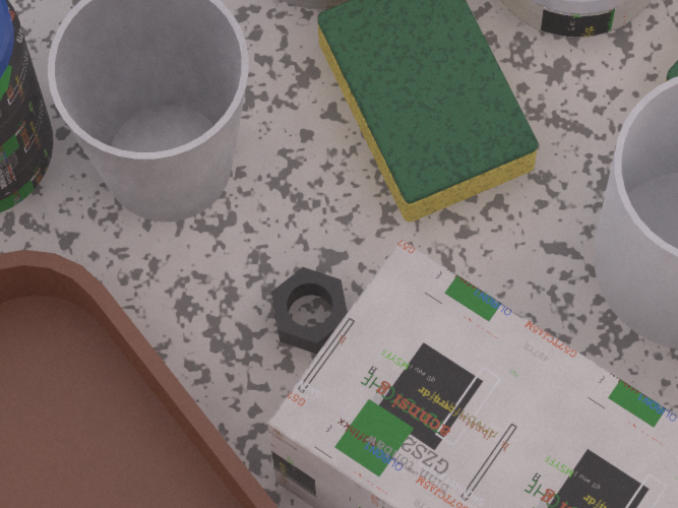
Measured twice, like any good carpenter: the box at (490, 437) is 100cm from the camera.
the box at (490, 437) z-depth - 100cm
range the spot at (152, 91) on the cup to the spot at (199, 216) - 6cm
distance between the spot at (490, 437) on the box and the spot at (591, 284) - 14cm
